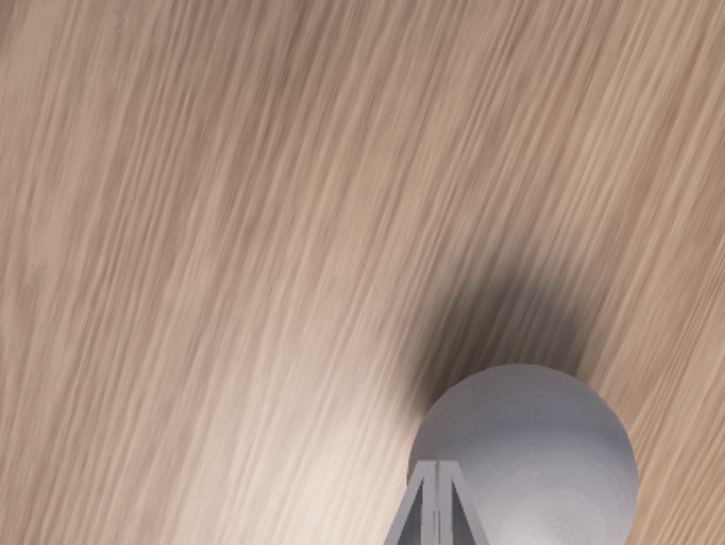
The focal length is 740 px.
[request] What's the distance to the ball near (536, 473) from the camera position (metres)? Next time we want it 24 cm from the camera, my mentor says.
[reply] 0.179 meters
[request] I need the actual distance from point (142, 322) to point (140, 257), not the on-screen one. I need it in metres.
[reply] 0.02 meters
